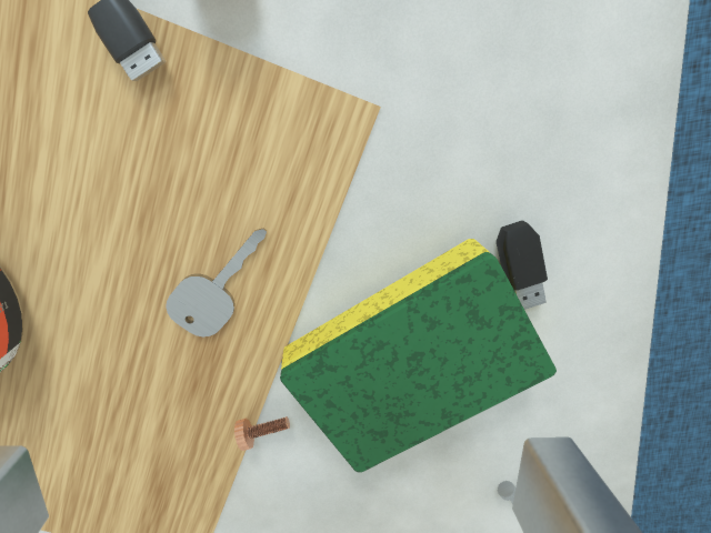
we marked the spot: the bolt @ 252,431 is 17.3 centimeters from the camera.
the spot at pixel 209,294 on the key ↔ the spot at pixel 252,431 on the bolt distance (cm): 6
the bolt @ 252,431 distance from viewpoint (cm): 17.3
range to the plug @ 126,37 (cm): 11.8
